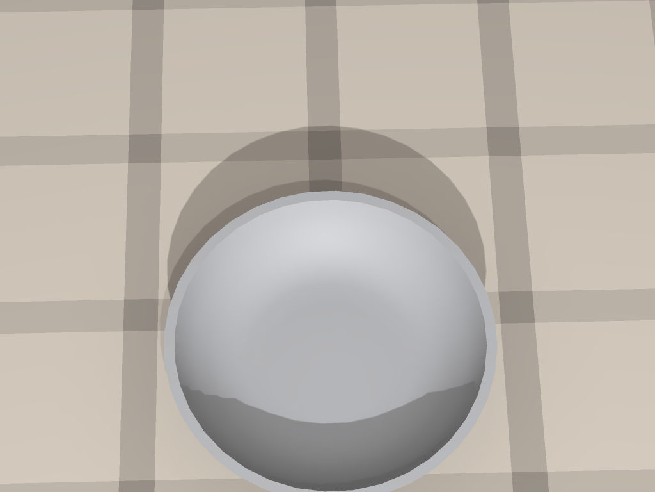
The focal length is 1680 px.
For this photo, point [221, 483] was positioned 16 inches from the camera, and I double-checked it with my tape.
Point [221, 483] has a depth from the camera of 16 inches.
